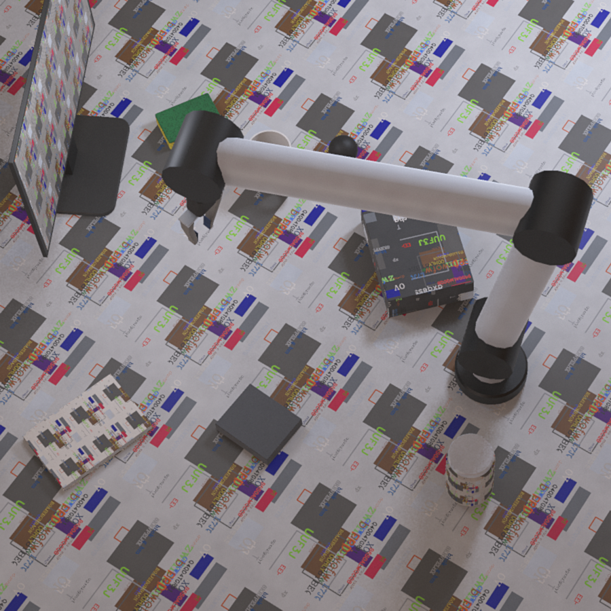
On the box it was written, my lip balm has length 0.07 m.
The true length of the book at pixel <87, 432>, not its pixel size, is 0.19 m.
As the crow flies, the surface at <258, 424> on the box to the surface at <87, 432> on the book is 0.3 m.
